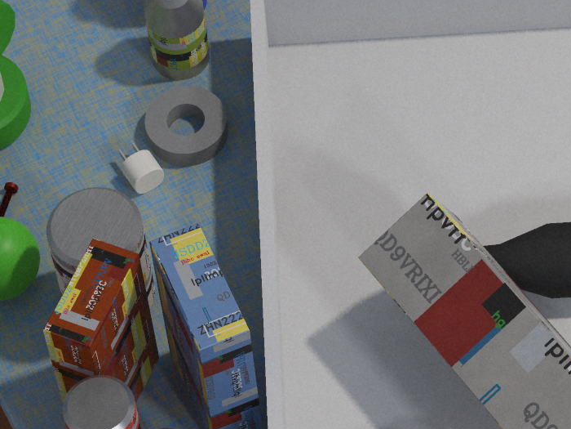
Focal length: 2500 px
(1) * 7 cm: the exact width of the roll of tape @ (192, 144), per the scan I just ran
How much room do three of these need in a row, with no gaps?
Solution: 21 cm.
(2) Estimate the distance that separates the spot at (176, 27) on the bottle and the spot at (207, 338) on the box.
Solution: 38 cm.
